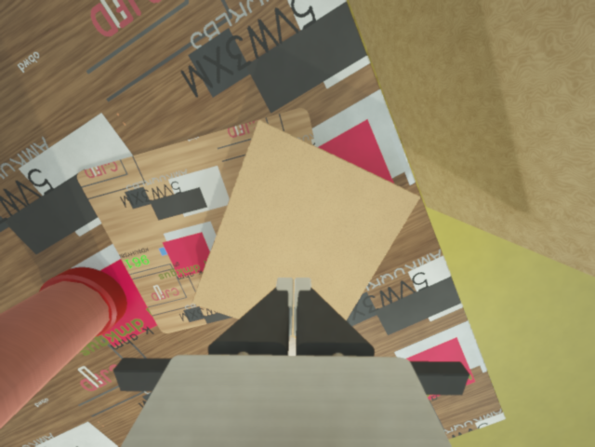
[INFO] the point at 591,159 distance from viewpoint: 41.7 centimeters
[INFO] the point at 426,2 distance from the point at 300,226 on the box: 72.4 centimeters
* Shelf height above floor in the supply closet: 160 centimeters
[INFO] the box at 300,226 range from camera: 23.9 centimeters
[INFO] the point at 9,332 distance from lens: 19.8 centimeters
